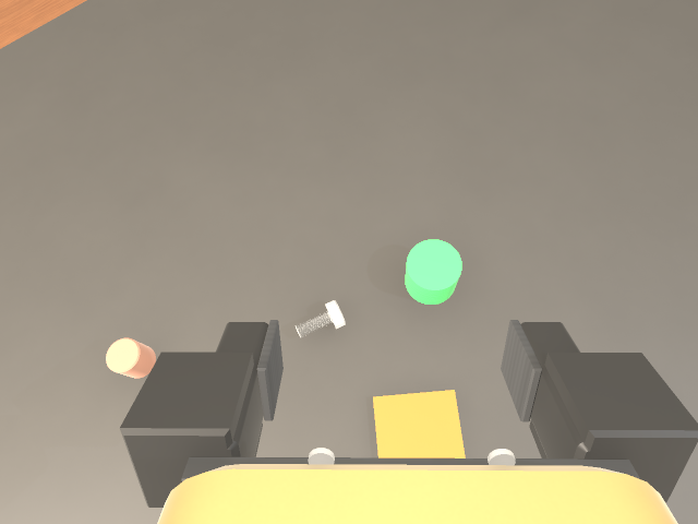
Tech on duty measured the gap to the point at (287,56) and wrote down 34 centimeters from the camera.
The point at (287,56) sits 34 centimeters from the camera.
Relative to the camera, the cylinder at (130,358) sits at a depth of 24.3 centimeters.
